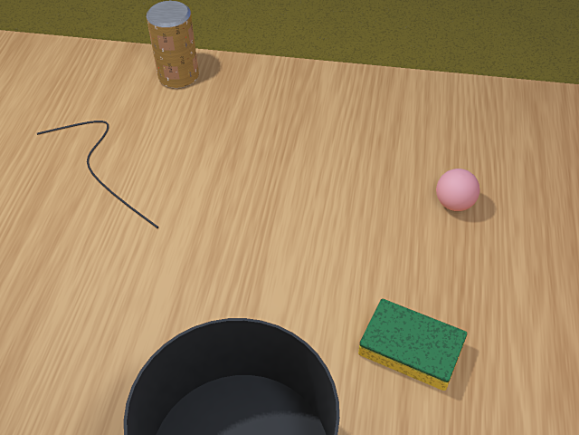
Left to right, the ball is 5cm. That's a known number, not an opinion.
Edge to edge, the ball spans 5cm.
